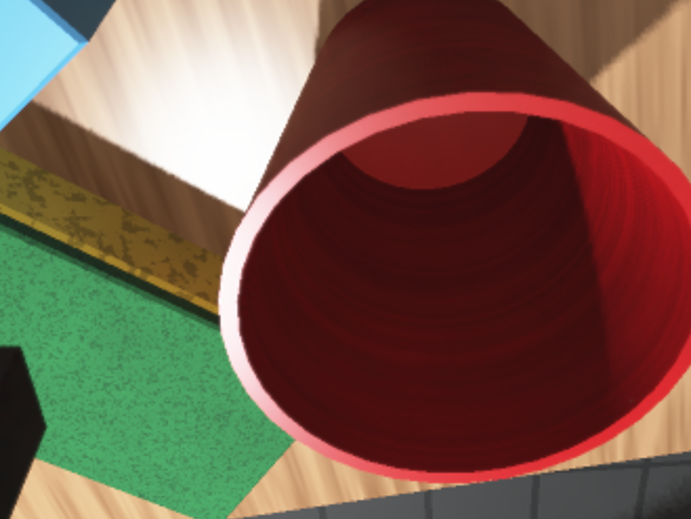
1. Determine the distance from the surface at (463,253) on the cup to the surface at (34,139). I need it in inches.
4.6 in.
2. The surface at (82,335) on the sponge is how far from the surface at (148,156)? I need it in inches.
2 in.
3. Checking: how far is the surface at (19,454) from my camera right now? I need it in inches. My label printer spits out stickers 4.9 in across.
4.3 in.
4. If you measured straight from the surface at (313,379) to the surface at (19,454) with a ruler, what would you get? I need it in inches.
2.9 in.
